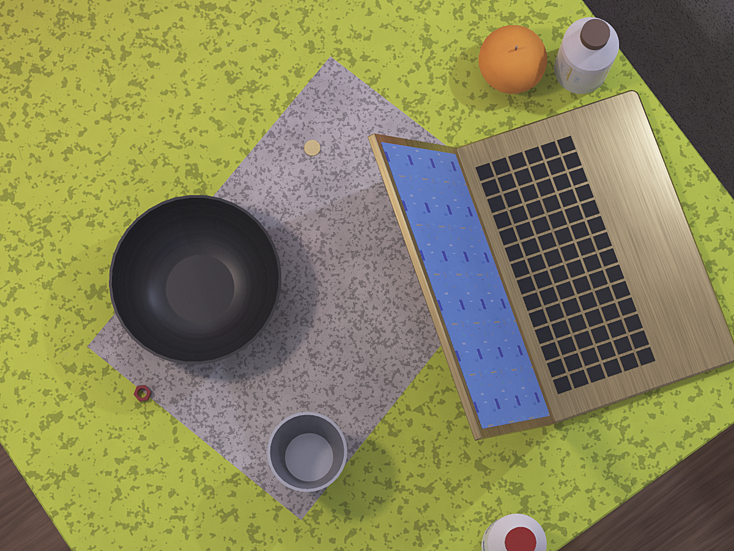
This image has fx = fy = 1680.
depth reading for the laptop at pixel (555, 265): 1.82 metres
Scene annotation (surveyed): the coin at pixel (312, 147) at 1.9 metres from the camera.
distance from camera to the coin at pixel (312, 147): 1.9 metres
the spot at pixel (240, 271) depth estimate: 1.87 metres
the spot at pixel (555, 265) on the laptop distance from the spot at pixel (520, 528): 0.32 metres
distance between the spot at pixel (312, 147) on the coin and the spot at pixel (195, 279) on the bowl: 0.2 metres
